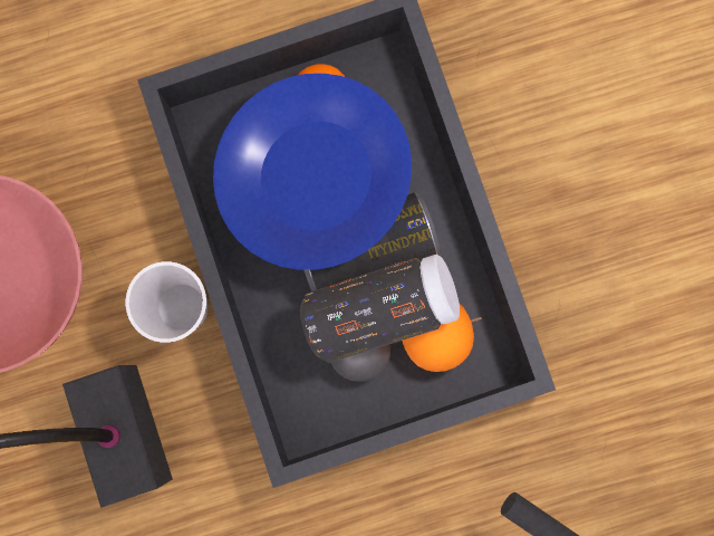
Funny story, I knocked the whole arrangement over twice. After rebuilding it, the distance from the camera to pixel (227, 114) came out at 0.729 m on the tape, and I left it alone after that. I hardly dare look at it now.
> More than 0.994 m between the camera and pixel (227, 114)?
No.
